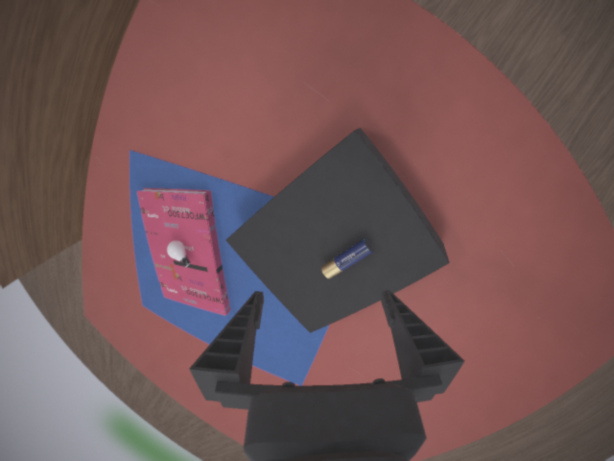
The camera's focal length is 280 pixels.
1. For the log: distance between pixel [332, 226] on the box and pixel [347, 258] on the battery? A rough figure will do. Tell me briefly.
I'd say 3 cm.
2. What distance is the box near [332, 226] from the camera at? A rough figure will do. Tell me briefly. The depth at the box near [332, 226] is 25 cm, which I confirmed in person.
Depth: 25 cm.
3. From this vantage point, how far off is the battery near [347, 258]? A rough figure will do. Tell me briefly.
24 cm from the camera.
